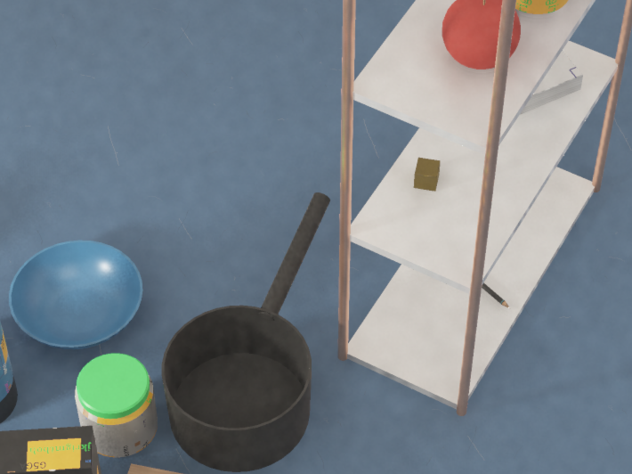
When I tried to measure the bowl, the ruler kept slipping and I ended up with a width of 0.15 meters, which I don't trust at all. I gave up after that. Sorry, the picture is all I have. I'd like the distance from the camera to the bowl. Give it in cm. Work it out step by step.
Actual span ≈ 15.8 cm
Opposite edges: (9, 294), (141, 294)
Apparent span = 141 − 9 = 132 px
Focal length ≈ 1770 px
Distance from the camera = focal length × actual span ÷ apparent span = 1770 × 15.8 ÷ 132 = 211.9 cm
